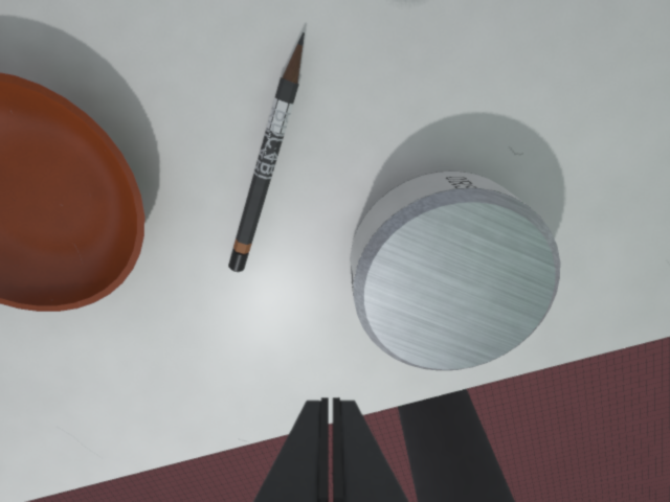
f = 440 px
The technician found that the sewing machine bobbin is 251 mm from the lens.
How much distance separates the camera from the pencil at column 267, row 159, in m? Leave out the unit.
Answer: 0.18
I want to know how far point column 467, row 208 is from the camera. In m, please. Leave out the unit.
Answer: 0.162
